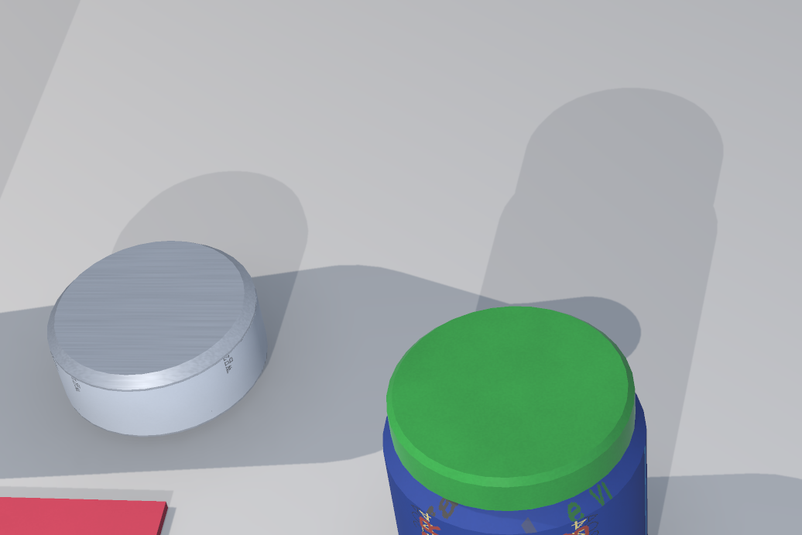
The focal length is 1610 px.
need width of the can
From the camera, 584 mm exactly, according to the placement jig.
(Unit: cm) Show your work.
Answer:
Distance from the camera = 58.4 cm (as stated)
Opposite edges: (58, 372), (258, 305)
Span in the image = √((258 − 58)² + (372 − 305)²) = 211 px
Actual span = distance from the camera × span in the image ÷ focal length = 58.4 × 211 ÷ 1610 = 7.7 cm
